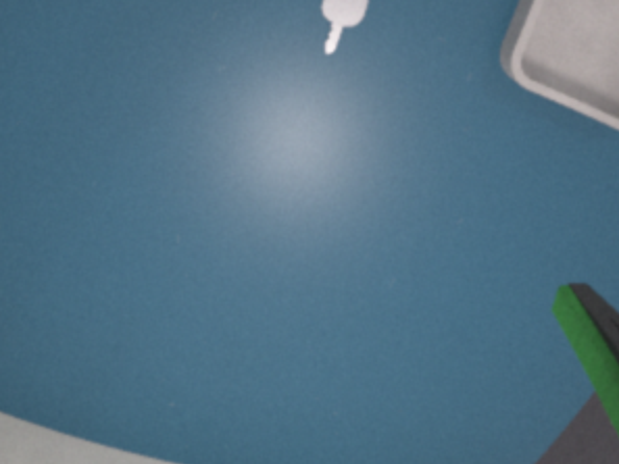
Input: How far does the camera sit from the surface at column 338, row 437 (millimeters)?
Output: 503mm
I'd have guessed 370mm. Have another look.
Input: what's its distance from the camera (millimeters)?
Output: 503mm
